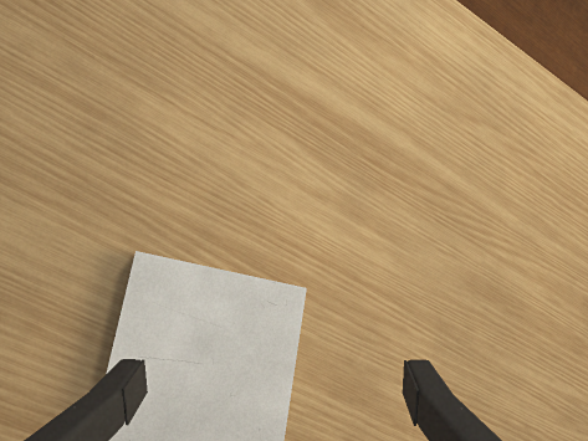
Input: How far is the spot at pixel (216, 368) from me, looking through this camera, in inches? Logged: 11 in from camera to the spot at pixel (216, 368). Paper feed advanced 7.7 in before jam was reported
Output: 11 in
